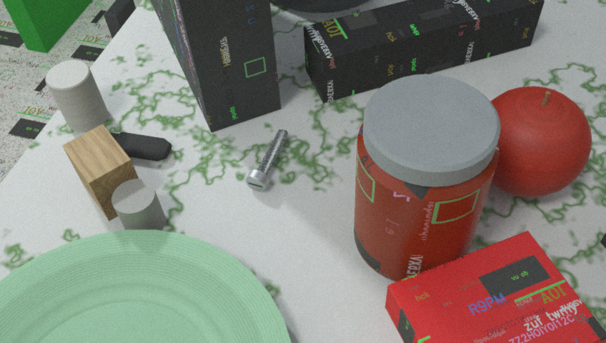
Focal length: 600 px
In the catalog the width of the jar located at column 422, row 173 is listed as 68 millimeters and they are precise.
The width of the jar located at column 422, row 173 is 68 millimeters.
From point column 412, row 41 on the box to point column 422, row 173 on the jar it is 193 millimeters.
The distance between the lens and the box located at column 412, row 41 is 444 millimeters.
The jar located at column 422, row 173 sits 279 millimeters from the camera.
